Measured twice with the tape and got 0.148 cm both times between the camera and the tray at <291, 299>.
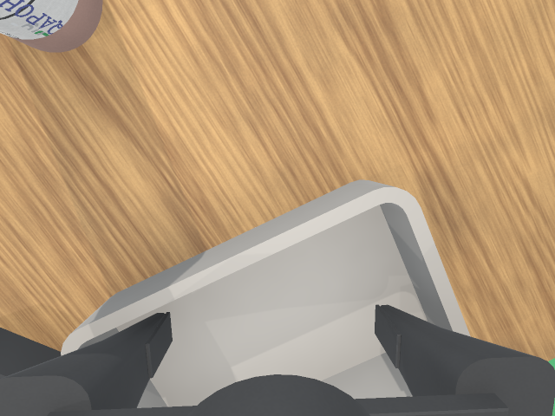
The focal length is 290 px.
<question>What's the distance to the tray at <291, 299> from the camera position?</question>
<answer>I think there's been a mix-up: it looks like 0.148 m, not 0.148 cm.</answer>
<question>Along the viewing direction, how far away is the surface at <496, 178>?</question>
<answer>0.144 m or so.</answer>
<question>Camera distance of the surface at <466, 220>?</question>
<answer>0.147 m from the camera.</answer>
